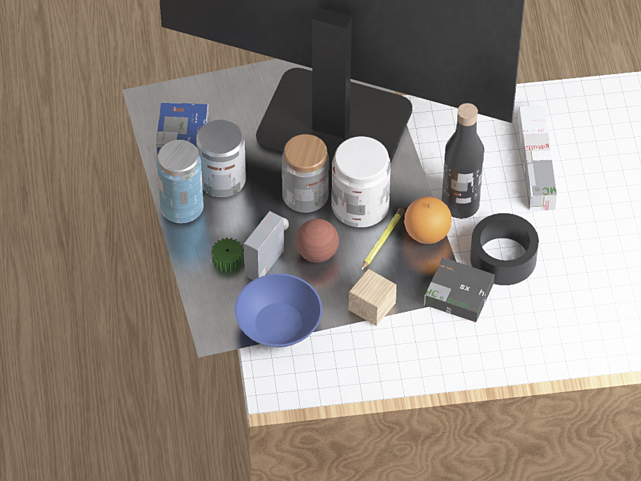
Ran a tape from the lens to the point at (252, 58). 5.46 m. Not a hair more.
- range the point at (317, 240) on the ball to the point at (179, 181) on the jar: 0.23 m
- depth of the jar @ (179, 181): 4.04 m
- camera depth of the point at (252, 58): 5.46 m
